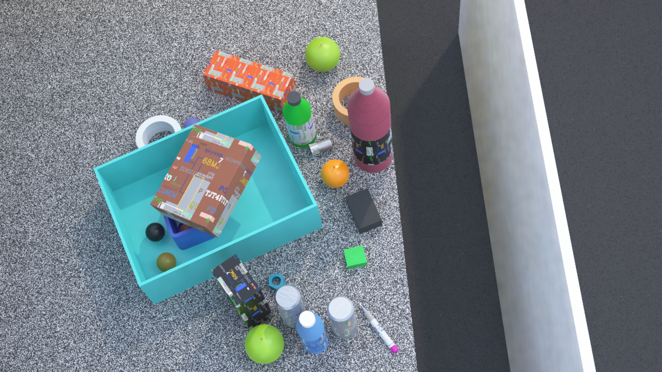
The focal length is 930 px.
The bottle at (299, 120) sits 201 centimetres from the camera.
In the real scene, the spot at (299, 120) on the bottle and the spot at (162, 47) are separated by 48 centimetres, point to point.
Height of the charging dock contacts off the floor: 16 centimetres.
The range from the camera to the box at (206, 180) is 192 centimetres.
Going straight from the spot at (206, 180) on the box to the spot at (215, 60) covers 37 centimetres.
